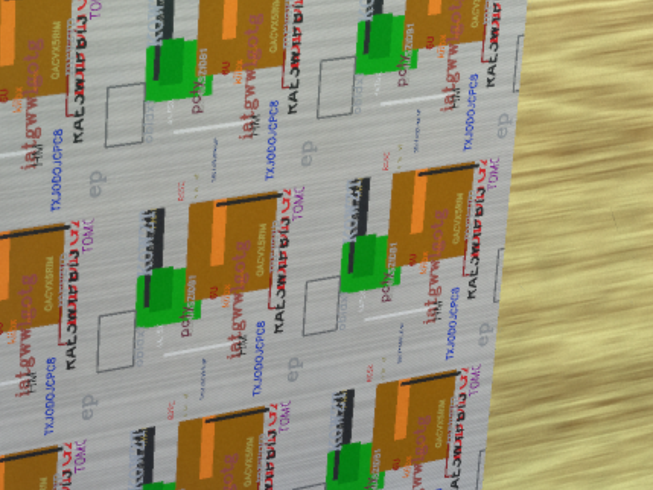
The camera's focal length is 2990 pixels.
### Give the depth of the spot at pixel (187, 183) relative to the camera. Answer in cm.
72.9cm or so.

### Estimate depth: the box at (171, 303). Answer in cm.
That's 73.9cm.

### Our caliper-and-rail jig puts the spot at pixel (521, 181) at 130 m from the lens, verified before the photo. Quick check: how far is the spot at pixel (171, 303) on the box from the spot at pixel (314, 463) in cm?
approx 6.9cm

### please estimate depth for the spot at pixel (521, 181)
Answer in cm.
About 130cm, going by the photo. Is 130 m a typo?

